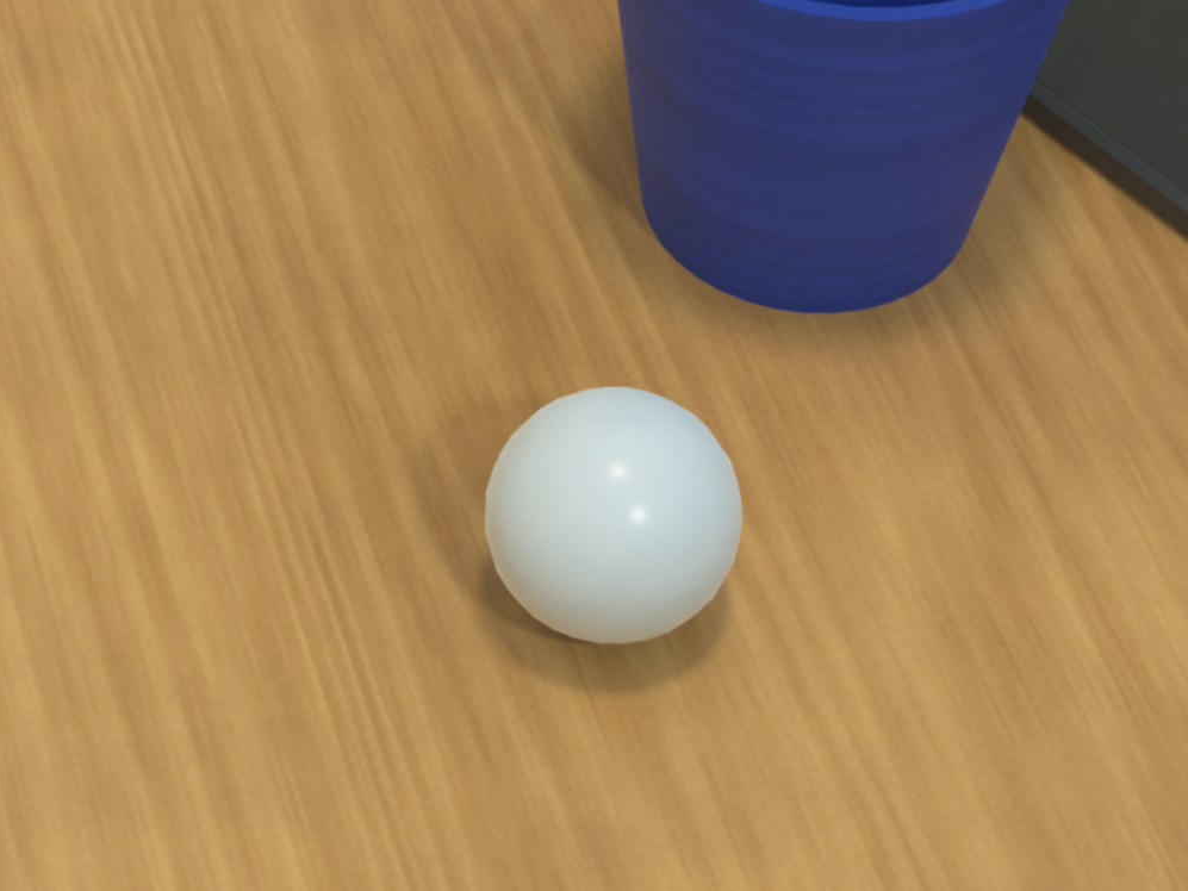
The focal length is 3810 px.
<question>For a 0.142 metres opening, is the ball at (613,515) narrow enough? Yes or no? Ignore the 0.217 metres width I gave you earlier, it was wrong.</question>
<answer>Yes</answer>
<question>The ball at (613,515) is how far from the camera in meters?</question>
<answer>Roughly 0.572 metres from the viewpoint.</answer>
